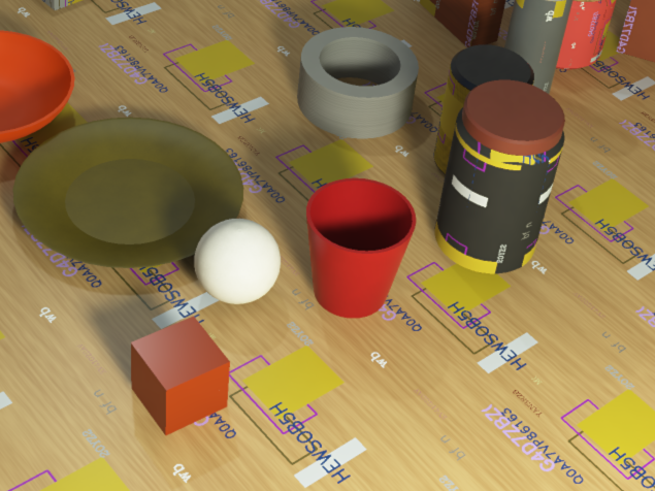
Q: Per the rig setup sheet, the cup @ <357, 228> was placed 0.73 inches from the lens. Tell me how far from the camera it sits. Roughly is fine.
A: About 42 inches, going by the photo. Is 0.73 inches a typo?
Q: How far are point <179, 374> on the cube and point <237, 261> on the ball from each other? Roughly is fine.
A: It comes to 4 inches.
